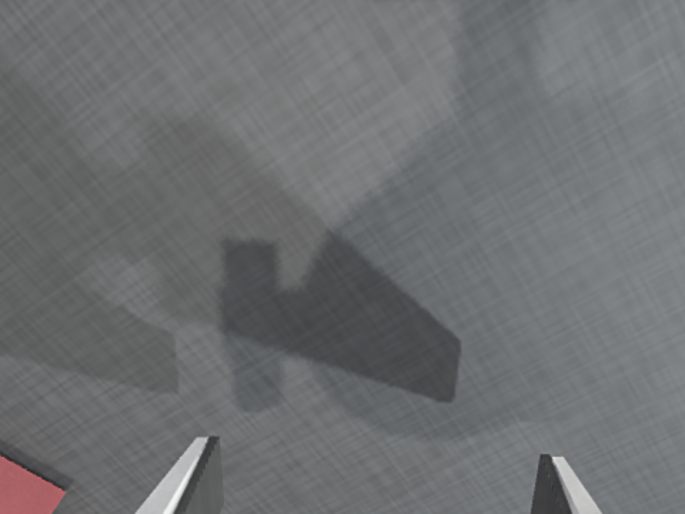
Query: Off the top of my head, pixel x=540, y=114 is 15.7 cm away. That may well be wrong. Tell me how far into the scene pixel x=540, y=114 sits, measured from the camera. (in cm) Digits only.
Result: 11
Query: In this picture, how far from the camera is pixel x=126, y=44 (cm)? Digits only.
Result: 11.1
